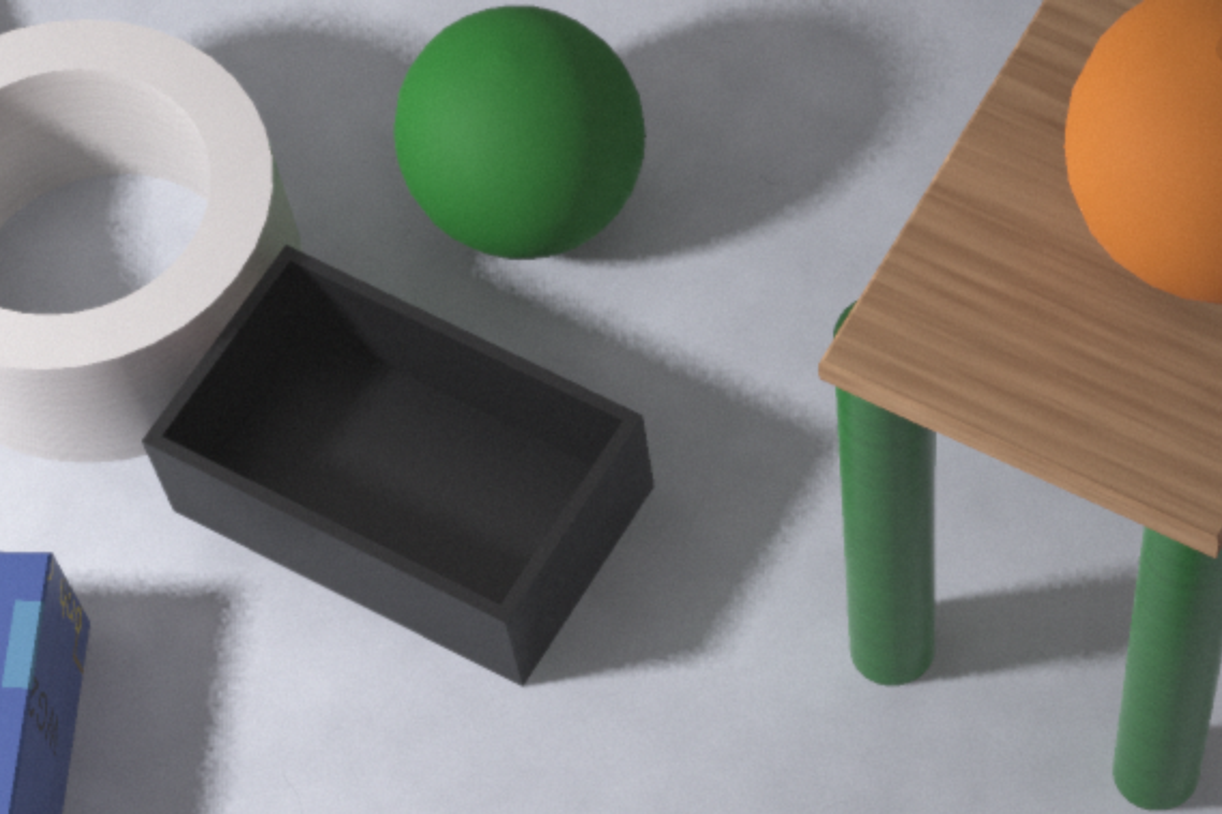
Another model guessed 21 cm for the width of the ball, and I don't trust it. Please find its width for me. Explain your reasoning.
Distance ≈ 82.7 cm
Edge pixels: (417, 56), (620, 208)
Apparent span = √((620 − 417)² + (208 − 56)²) = 254 px
Focal length ≈ 3160 px
True span = distance × apparent span ÷ focal length = 82.7 × 254 ÷ 3160 = 6.6 cm
